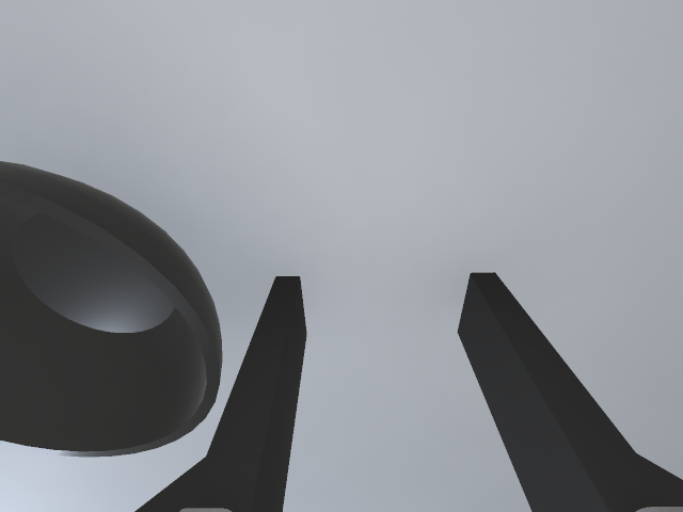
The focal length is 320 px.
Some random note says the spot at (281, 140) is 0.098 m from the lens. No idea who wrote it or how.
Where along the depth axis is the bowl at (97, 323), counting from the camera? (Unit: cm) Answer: 10.3 cm
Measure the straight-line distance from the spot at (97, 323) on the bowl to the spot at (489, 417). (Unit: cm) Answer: 15.7 cm
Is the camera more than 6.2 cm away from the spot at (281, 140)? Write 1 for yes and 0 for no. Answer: 1
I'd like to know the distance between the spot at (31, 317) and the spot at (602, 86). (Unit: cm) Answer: 16.6 cm
